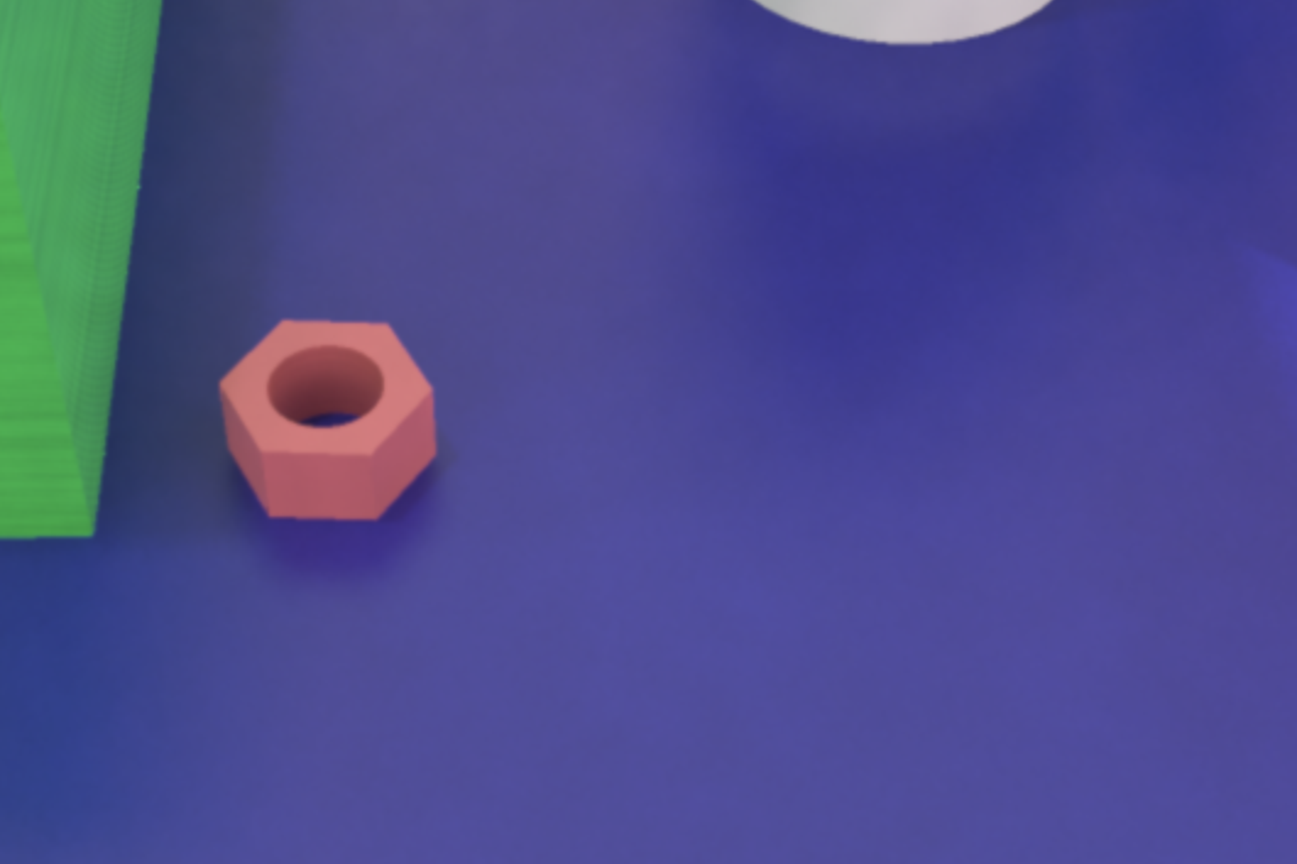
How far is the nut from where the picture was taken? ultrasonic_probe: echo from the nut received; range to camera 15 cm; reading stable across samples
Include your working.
Depth ~ 15.0 cm (given)
Answer: 15.0 cm
